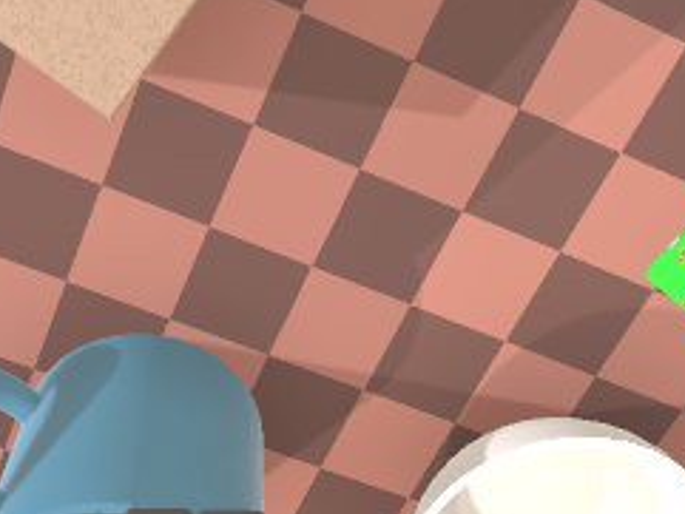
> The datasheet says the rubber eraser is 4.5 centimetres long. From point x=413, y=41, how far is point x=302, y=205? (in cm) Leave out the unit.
5.4
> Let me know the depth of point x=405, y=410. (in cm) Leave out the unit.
30.3
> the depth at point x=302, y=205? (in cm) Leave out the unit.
27.2
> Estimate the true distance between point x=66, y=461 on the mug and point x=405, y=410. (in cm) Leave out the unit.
11.5
